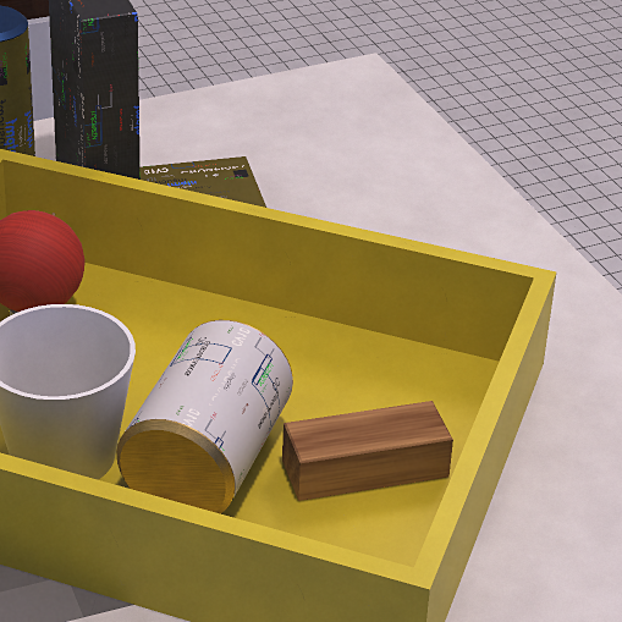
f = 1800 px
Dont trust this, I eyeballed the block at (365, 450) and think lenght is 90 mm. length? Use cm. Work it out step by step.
Distance from the camera ≈ 107.7 cm
Edge pixels: (284, 462), (451, 437)
Apparent size = √((451 - 284)² + (462 - 437)²) = 169 px
True size = distance from the camera · apparent size / focal length = 107.7 · 169 / 1800 = 10.1 cm
